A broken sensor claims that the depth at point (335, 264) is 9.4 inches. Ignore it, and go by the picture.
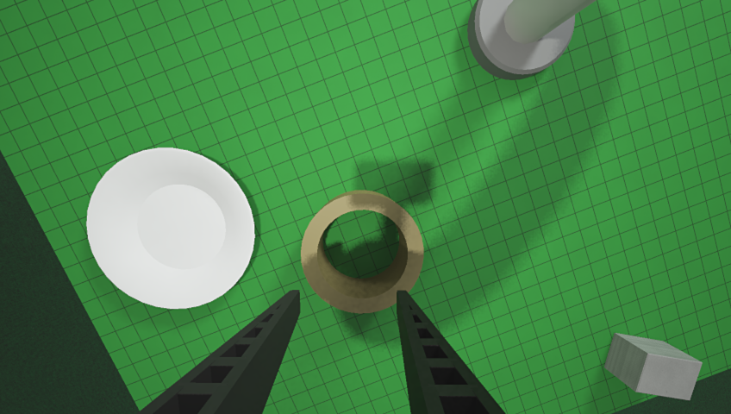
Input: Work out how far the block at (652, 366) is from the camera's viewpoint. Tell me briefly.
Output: The camera is 11.2 inches from the block at (652, 366).
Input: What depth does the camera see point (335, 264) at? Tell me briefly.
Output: It's 11.8 inches away.
